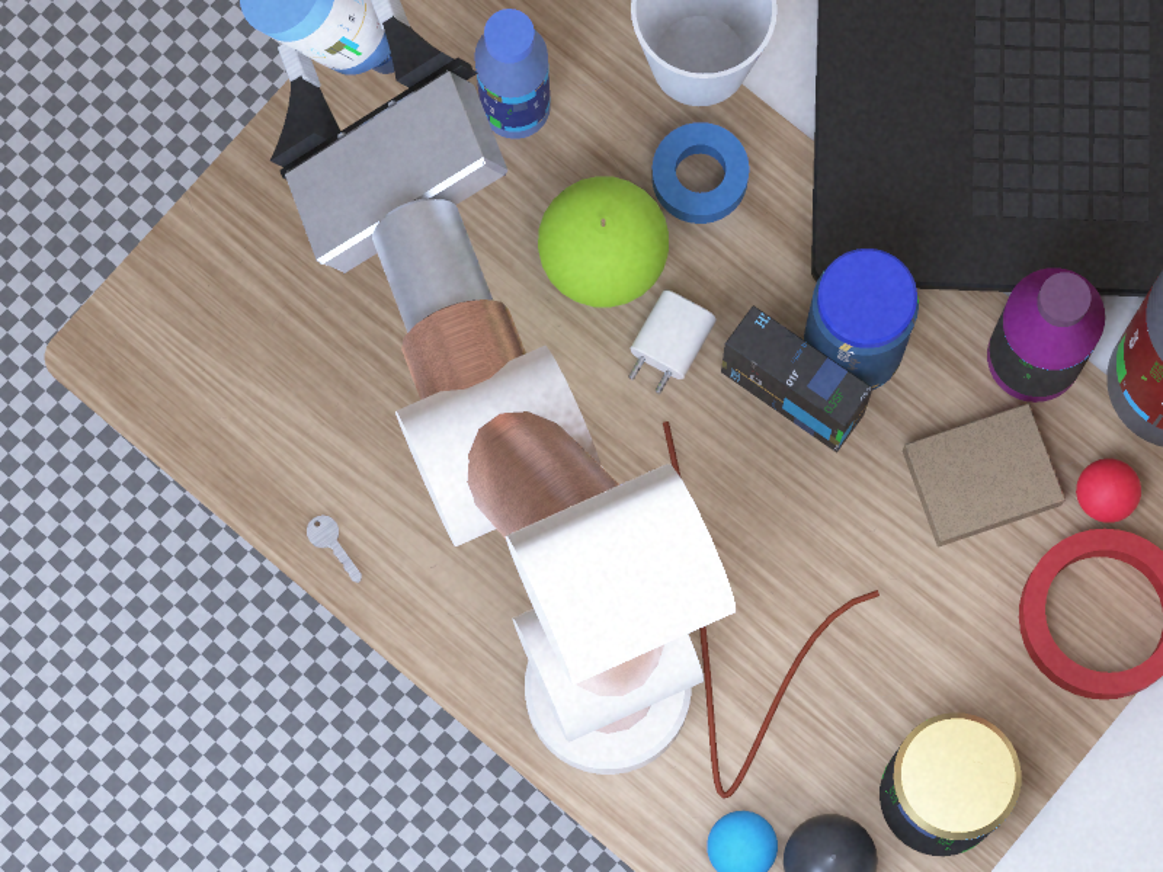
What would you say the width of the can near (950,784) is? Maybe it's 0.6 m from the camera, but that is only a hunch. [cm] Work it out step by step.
Distance ≈ 188.6 cm
Opposite edges: (904, 740), (993, 829)
Size in pixels = √((993 - 904)² + (829 - 740)²) = 126 px
Focal length ≈ 3270 px
Actual size = distance × size in pixels / focal length = 188.6 × 126 / 3270 = 7.3 cm
